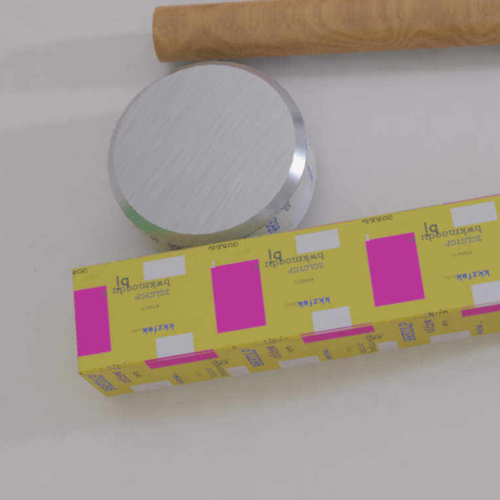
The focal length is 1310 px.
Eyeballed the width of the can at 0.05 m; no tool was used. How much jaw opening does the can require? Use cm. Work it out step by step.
Depth ~ 54.4 cm
Edge pixels: (107, 170), (308, 135)
Size in pixels = sqrt((308 - 107)**2 + (170 - 135)**2) = 204 px
True size = depth * size in pixels / focal length = 54.4 * 204 / 1310 = 8.5 cm
